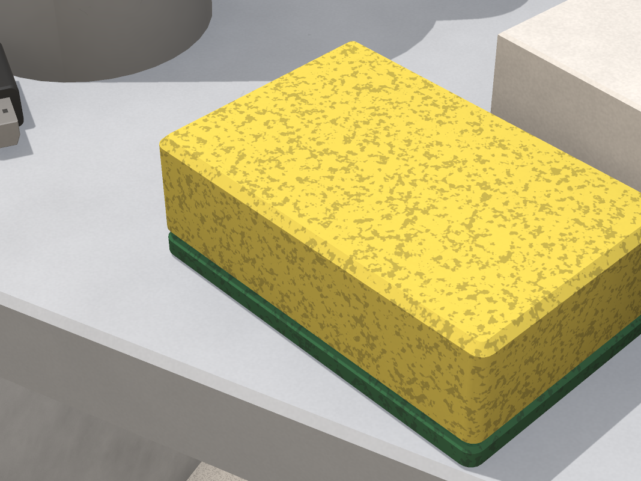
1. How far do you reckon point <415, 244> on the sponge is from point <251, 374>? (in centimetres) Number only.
4.8
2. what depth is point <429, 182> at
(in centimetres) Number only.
28.4
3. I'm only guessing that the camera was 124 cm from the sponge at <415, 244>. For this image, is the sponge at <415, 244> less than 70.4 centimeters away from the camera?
Yes
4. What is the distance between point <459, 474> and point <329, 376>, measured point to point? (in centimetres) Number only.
3.7
